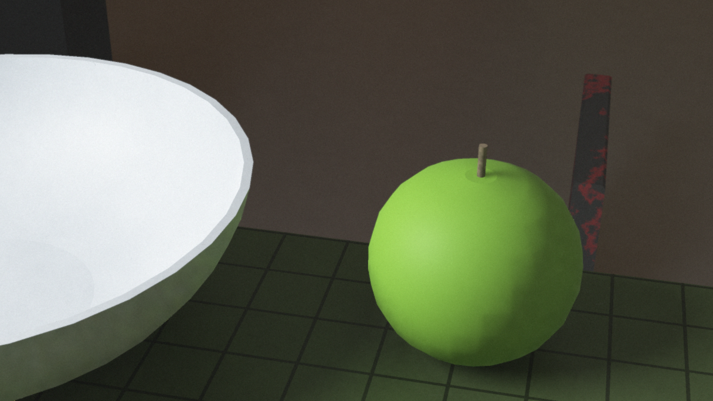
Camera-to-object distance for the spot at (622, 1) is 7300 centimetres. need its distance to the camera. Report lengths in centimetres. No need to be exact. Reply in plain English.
It looks closer to 287 centimetres, so I'd double-check that 7300 centimetres.
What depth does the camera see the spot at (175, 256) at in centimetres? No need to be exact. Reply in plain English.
Approximately 38 centimetres.
